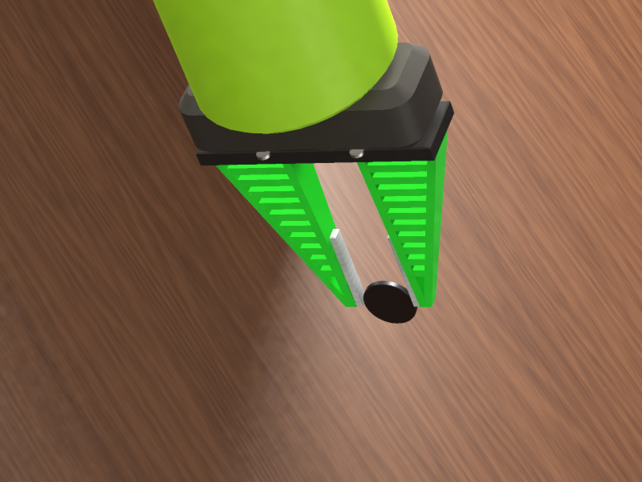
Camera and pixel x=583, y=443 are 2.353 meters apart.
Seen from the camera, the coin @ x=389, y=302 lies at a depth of 1.14 meters.
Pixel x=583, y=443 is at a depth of 2.353 meters.
